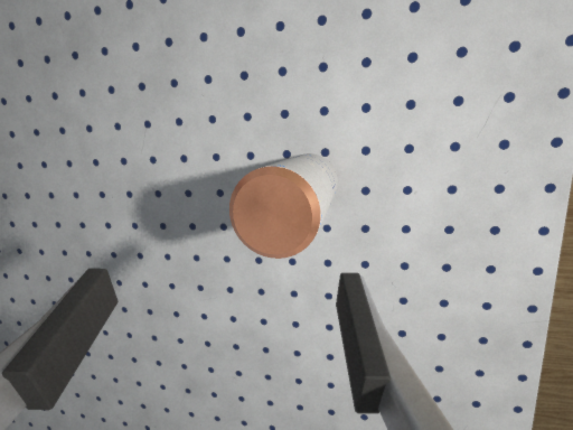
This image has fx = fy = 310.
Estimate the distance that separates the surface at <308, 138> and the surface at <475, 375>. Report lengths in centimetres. 28.2 cm
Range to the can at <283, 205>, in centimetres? 16.8 cm
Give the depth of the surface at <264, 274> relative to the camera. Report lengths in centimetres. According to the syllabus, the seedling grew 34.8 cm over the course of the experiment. 33.3 cm
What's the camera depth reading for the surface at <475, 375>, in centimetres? 30.7 cm
